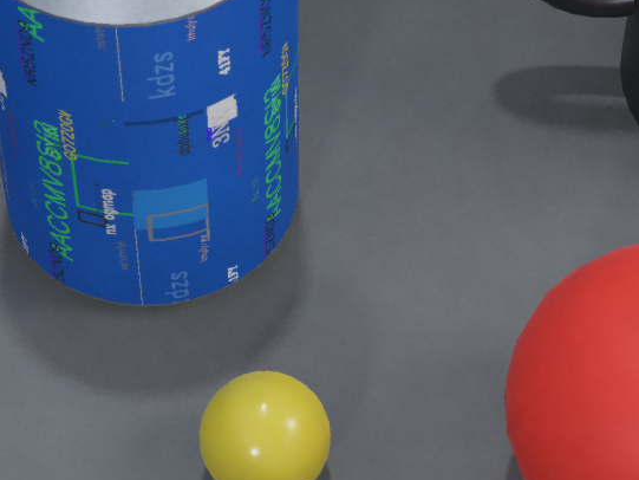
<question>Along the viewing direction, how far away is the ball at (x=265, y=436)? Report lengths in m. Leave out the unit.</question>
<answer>0.514</answer>
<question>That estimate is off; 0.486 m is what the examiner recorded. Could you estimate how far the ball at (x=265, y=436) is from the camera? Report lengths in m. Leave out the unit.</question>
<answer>0.486</answer>
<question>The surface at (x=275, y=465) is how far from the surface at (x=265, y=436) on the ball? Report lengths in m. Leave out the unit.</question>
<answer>0.006</answer>
